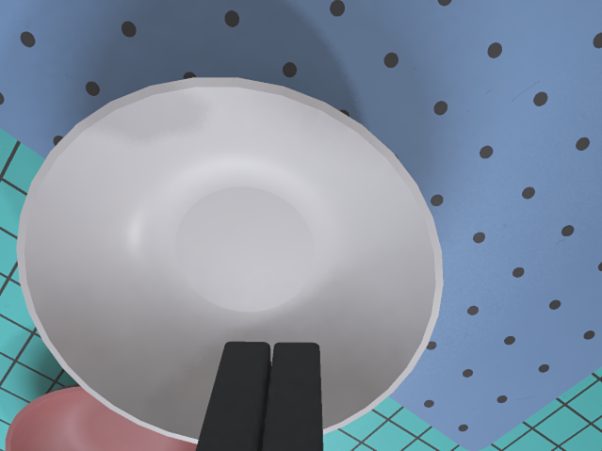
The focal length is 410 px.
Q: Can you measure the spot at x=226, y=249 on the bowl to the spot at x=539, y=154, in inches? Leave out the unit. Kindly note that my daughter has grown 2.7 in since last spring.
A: 6.2
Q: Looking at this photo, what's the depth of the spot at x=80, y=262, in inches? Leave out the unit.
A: 7.4
